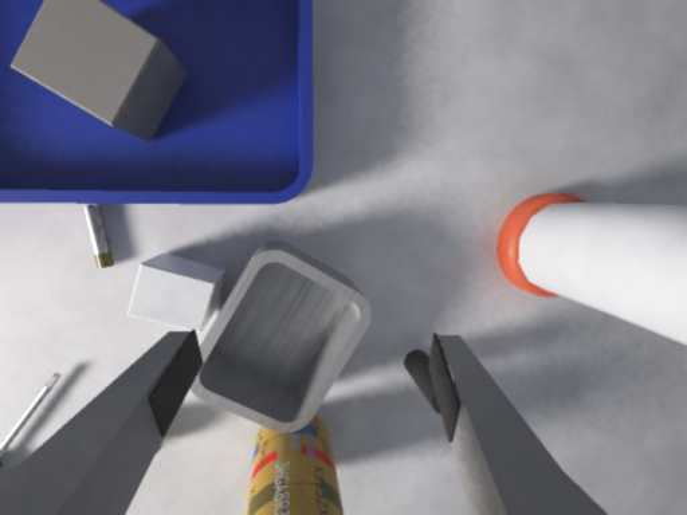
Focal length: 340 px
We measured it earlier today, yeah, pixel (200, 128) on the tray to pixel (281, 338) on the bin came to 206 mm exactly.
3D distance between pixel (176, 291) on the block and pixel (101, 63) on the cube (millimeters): 161
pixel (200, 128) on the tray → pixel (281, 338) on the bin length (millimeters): 206
